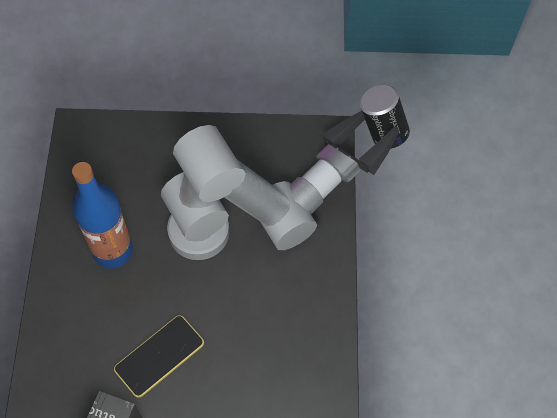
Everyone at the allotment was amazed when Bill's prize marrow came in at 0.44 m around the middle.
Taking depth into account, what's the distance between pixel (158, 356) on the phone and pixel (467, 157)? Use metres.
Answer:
My estimate is 1.32 m.
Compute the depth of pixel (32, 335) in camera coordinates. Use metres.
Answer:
1.56 m from the camera.
